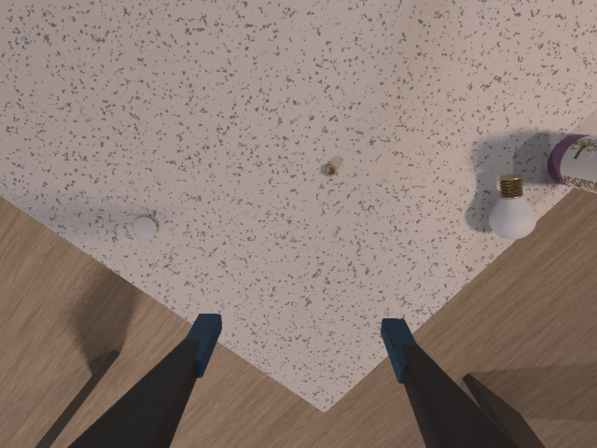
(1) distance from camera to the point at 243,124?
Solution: ~0.282 m
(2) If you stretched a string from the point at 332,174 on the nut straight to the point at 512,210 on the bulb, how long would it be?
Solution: ~0.151 m
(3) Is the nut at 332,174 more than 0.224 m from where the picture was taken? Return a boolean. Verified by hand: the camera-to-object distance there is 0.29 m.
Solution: true
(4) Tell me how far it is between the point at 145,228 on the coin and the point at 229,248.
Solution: ~0.079 m
